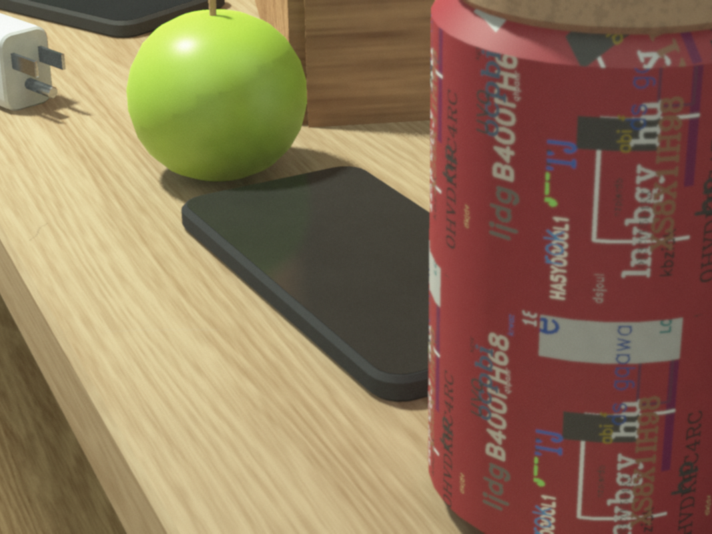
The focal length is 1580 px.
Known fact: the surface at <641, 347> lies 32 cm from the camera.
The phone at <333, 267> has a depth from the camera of 47 cm.
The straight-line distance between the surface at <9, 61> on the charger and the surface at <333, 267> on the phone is 21 cm.
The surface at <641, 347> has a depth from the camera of 32 cm.
